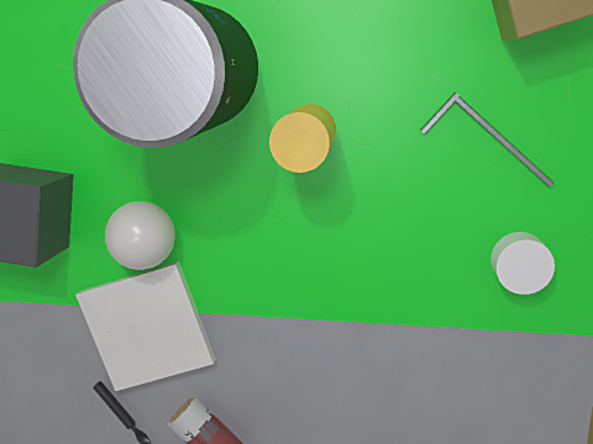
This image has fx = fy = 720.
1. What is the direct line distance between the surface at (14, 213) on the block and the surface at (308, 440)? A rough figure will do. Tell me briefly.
Somewhere around 10in.
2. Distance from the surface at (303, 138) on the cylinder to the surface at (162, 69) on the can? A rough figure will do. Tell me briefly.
Approximately 3in.
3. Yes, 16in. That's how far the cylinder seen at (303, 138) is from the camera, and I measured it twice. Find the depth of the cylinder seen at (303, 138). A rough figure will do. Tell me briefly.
That's 16in.
